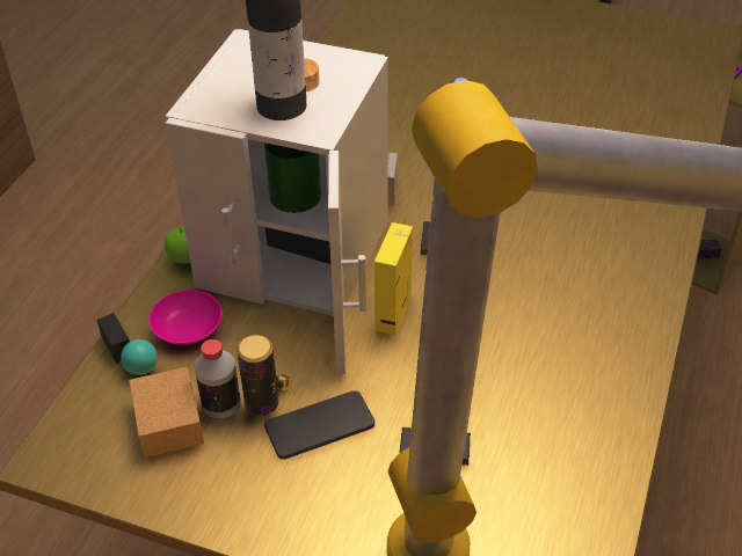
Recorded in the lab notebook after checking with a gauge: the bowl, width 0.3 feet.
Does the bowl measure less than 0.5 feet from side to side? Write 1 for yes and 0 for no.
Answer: 1
